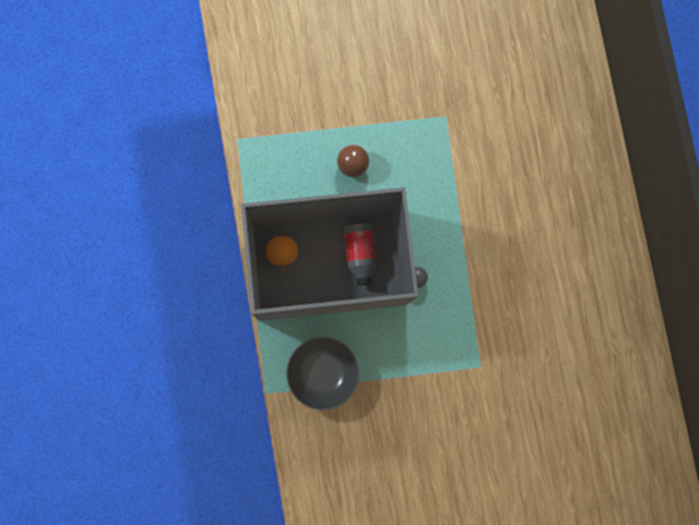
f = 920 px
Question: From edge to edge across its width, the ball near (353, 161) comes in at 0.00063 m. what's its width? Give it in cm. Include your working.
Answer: 0.00063 m can't be right, so I'll go by the picture.
Distance from the camera ≈ 183.7 cm
Edge pixels: (338, 160), (368, 160)
Span in pixels = 368 - 338 = 30 px
Real span = distance from the camera × span in pixels / focal length = 183.7 × 30 / 920 = 6.0 cm
